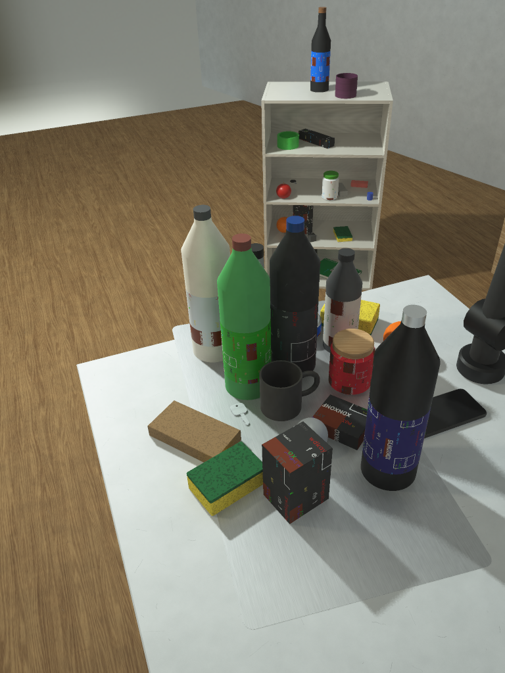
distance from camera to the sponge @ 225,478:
35.3in
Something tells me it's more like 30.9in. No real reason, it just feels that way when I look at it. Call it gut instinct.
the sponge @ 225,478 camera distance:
35.3in
